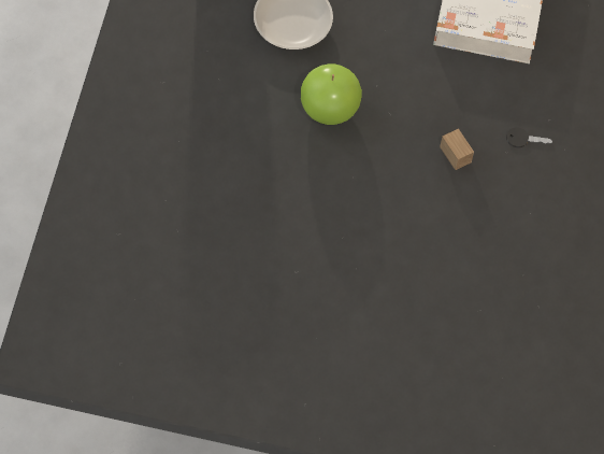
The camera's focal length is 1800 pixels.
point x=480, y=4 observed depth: 2.26 metres
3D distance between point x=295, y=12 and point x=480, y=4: 0.23 metres
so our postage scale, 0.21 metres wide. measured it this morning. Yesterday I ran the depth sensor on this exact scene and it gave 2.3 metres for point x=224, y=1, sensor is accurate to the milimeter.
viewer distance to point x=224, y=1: 2.3 metres
